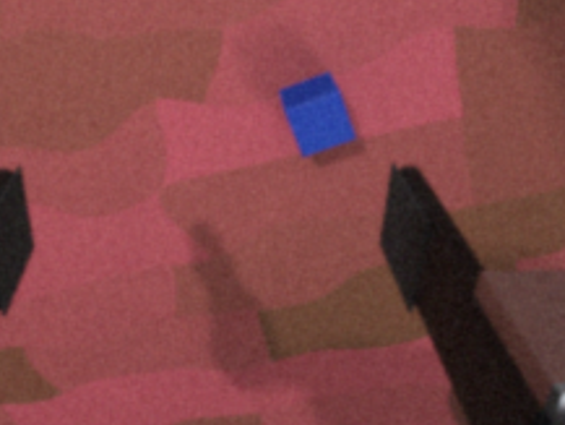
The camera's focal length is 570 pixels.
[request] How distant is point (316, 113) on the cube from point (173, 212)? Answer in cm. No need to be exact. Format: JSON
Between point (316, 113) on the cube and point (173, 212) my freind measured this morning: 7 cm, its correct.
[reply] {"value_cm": 7}
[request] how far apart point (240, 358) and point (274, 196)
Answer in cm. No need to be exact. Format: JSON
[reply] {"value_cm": 8}
